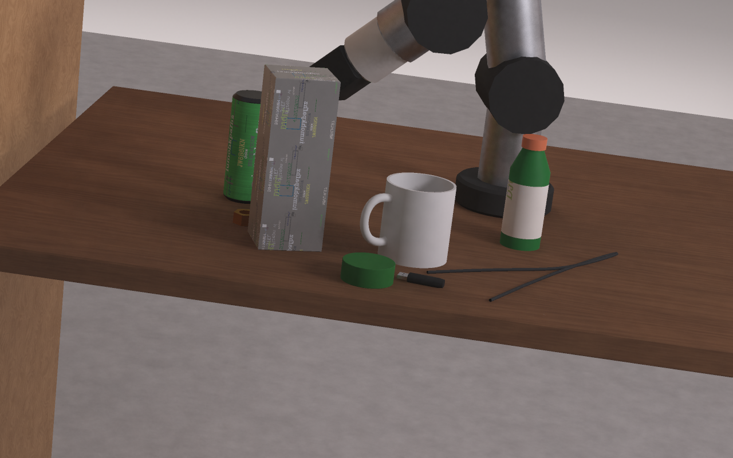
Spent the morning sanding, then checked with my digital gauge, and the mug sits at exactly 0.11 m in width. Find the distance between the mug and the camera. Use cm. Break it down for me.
Physical span = 11.0 cm (as stated)
Opposite edges: (361, 213), (450, 225)
Apparent span = √((450 - 361)² + (225 - 213)²) = 90 px
Focal length ≈ 1900 px
Depth = focal length × physical span / apparent span = 1900 × 11.0 / 90 = 232.2 cm
